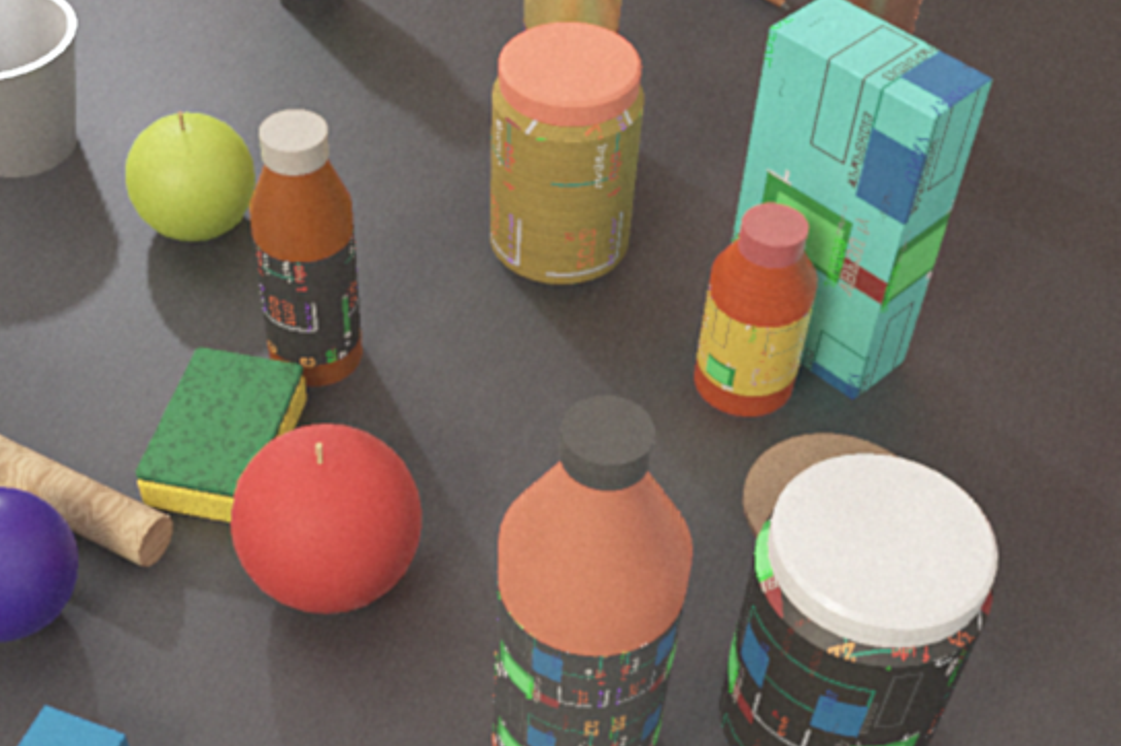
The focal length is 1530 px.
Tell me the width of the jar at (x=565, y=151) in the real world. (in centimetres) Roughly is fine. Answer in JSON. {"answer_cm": 7}
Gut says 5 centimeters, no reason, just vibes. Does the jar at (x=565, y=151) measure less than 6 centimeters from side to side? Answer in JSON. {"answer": false}
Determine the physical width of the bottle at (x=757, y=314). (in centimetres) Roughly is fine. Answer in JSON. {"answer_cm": 5}
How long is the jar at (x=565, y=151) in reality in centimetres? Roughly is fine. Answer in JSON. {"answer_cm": 13}
